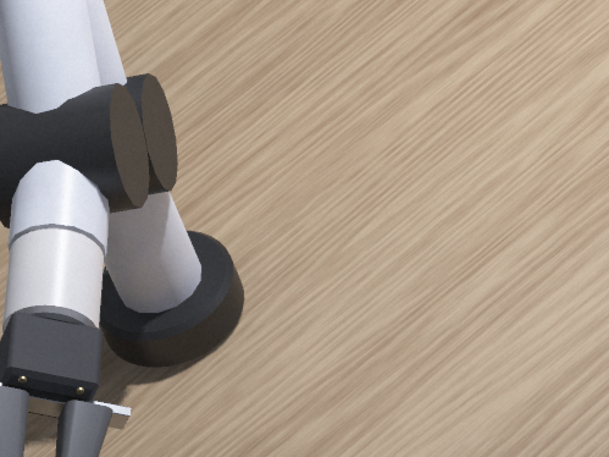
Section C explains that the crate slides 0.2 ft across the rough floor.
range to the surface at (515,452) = 6.2 ft
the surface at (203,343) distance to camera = 6.6 ft
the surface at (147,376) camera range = 6.7 ft
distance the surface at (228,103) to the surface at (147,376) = 0.9 ft
